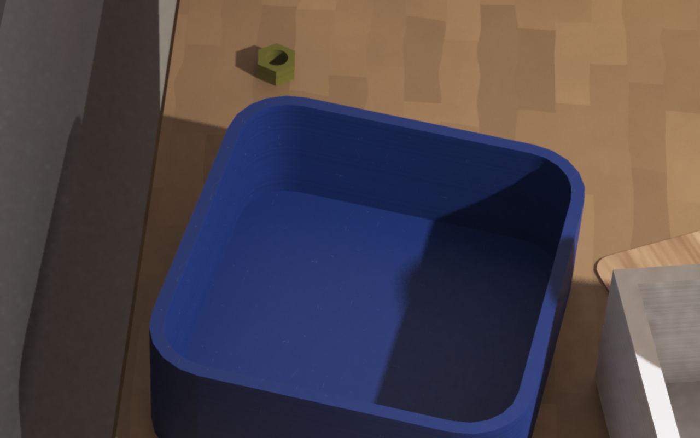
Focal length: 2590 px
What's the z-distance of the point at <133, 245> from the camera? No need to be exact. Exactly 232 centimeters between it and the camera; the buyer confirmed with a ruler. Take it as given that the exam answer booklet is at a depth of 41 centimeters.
232 centimeters
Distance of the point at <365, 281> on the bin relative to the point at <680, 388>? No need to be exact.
21 centimeters
